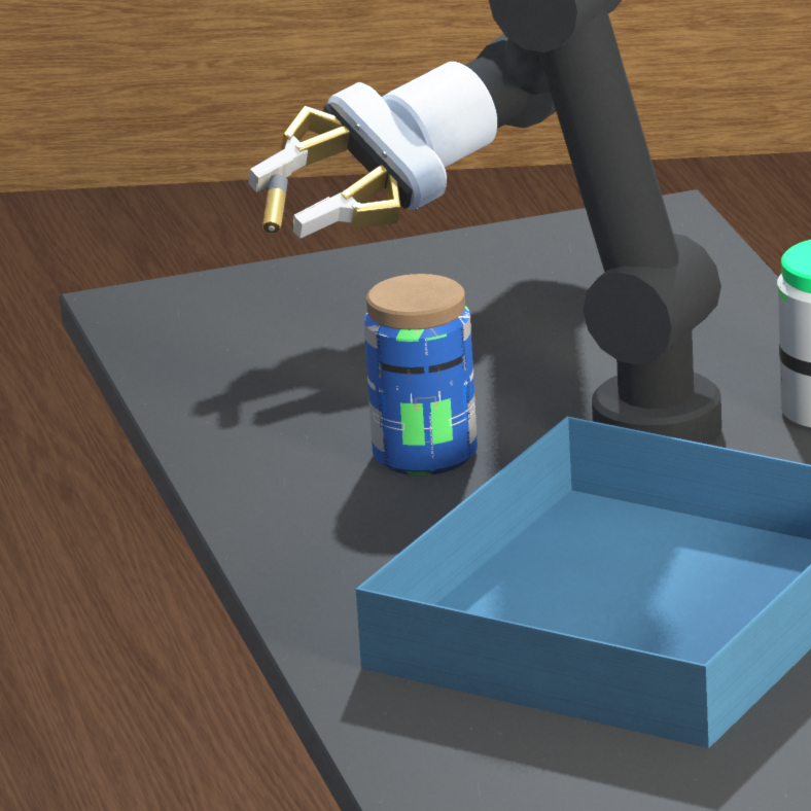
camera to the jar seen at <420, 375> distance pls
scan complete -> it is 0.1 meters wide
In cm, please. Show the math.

Actual size ≈ 10.0 cm (from the question)
Endpoints: (367, 378), (473, 371)
Size in the image = √((473 − 367)² + (378 − 371)²) = 106 px
Focal length ≈ 4870 px
Distance = focal length × actual size / size in the image = 4870 × 10.0 / 106 = 459.4 cm
